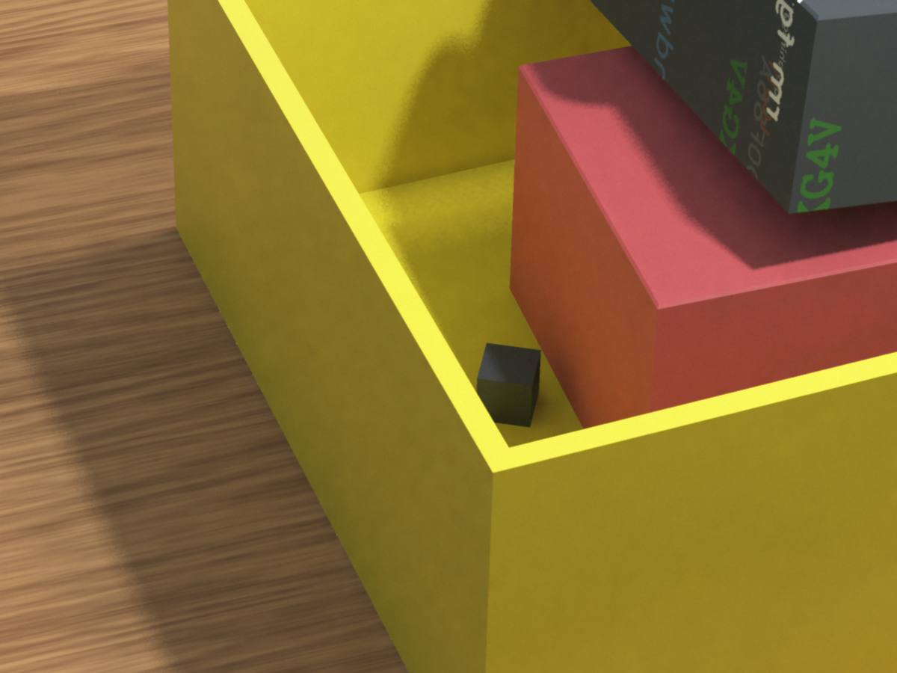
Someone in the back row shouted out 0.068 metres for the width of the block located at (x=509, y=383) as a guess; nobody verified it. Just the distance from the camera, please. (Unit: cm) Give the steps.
True size ≈ 1.8 cm
Opposite edges: (477, 381), (538, 389)
Apparent size = √((538 − 477)² + (389 − 381)²) = 62 px
Focal length ≈ 3560 px
Depth = focal length × true size / apparent size = 3560 × 1.8 / 62 = 103.4 cm
